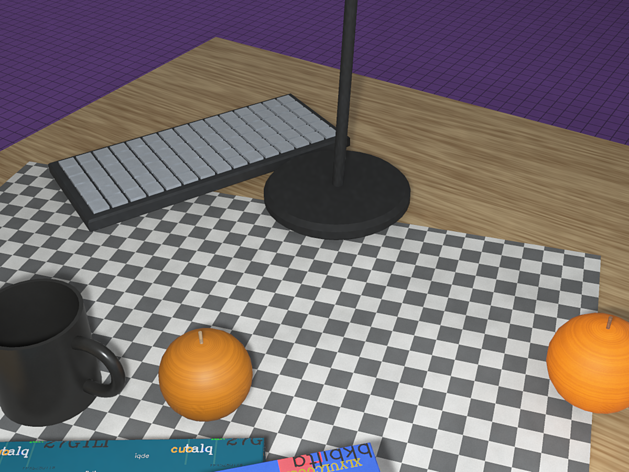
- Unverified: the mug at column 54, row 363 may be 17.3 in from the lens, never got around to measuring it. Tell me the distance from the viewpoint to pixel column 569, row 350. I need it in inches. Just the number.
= 22.3
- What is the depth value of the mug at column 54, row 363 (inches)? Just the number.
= 22.1
